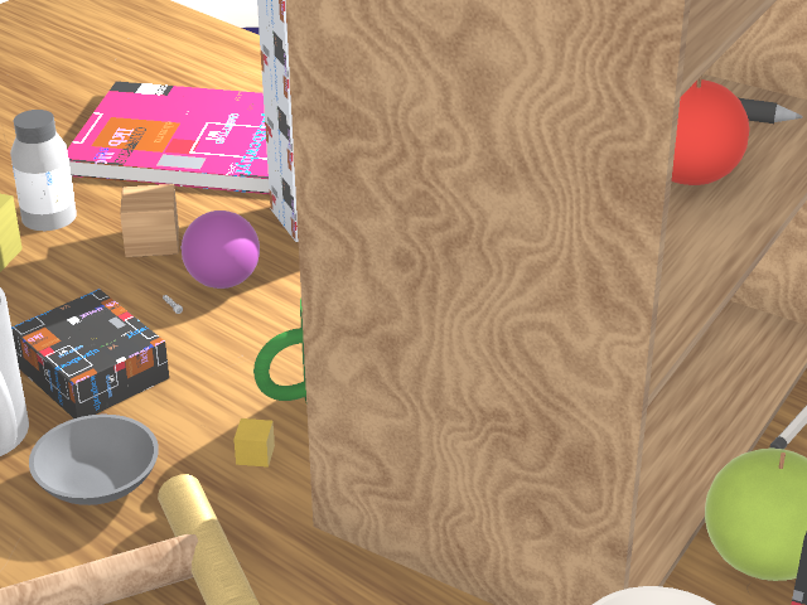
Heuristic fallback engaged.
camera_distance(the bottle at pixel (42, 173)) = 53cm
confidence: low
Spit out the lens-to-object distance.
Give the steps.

Real span ≈ 9.4 cm
Opposite edges: (31, 109), (51, 230)
Apparent span = sqrt((51 - 31)^2 + (230 - 109)^2) = 123 px
Focal length ≈ 1580 px
Depth = focal length * real span / apparent span = 1580 * 9.4 / 123 = 120.7 cm
